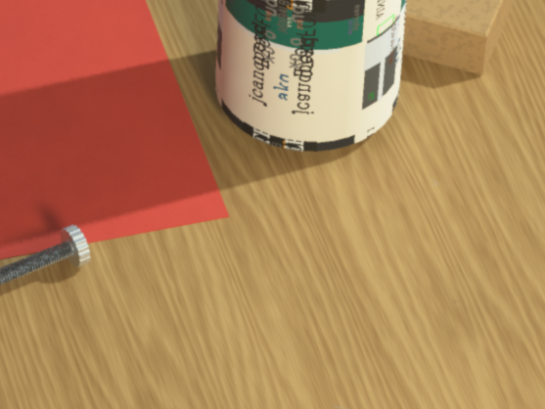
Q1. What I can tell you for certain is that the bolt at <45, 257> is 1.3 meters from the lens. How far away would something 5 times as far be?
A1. That comes to 6.5 meters.

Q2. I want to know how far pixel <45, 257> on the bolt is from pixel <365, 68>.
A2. It comes to 0.13 meters.

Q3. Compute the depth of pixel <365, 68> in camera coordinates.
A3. Depth: 1.32 meters.

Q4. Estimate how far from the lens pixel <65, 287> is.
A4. 1.3 meters from the camera.

